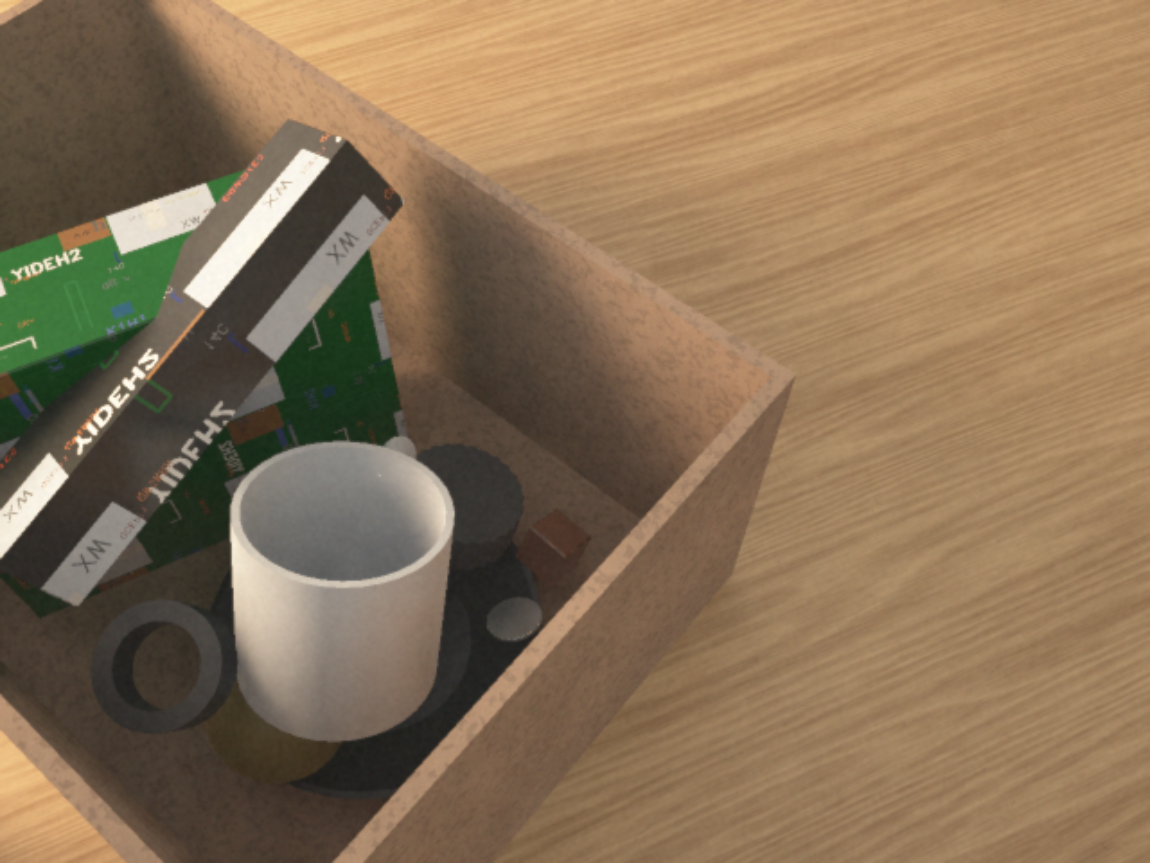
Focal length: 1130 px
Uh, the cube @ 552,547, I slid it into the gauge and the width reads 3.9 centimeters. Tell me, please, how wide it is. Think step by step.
Real span = 3.9 cm (your figure)
No estimate is needed, so the answer is 3.9 cm.
